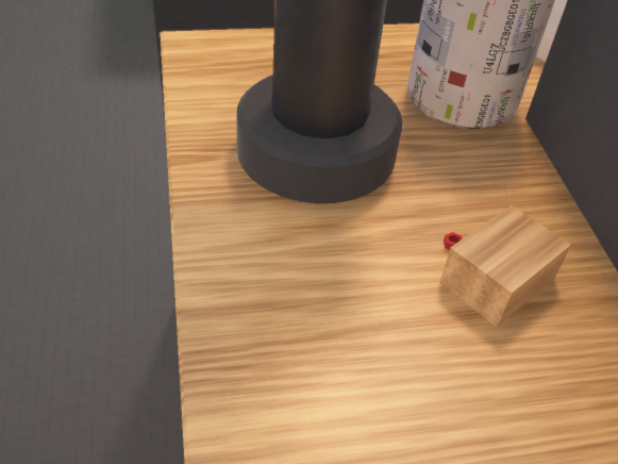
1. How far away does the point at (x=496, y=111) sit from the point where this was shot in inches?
It's roughly 17.8 in from the lens.
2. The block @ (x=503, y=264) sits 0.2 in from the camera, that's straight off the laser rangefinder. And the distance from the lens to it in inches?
It looks closer to 13.3 in, so I'd double-check that 0.2 in.
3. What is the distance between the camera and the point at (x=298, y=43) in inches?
Around 13.9 in.
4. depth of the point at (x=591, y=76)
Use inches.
15.5 in, roughly.
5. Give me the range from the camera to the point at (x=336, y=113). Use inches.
Depth: 14.9 in.
